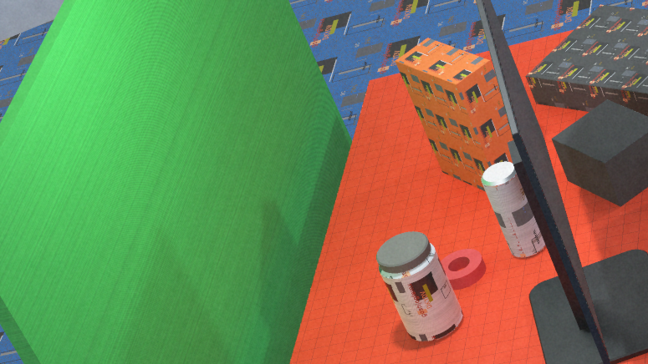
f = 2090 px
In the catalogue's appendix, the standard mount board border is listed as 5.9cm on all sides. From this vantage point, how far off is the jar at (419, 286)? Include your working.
Physical size ≈ 7.8 cm
Opposite edges: (392, 298), (445, 274)
Size in the image = √((445 − 392)² + (298 − 274)²) = 58 px
Depth = focal length × physical size / size in the image = 2090 × 7.8 / 58 = 281.1 cm
